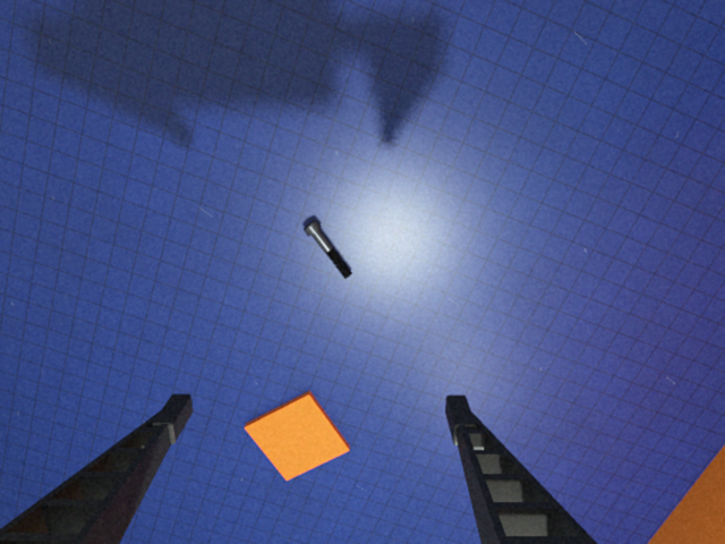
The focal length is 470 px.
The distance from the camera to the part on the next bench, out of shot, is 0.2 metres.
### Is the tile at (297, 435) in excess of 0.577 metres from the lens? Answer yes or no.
no

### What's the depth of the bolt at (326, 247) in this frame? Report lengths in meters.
0.343 metres

